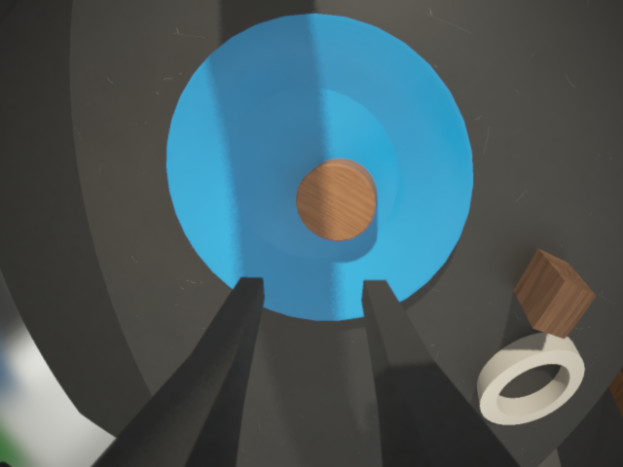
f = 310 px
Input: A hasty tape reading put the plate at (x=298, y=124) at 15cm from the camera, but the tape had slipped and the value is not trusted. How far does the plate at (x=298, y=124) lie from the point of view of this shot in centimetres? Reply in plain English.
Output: It's 19.5 centimetres away.
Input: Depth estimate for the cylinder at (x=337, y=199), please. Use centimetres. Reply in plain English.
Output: About 18.4 centimetres from the camera.
